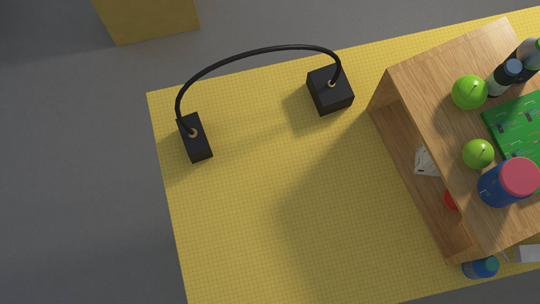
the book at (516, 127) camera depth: 49.4 in
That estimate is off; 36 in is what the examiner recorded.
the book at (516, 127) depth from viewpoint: 36 in
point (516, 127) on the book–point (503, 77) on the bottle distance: 3.5 in
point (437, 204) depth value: 42.9 in
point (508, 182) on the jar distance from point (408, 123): 13.1 in
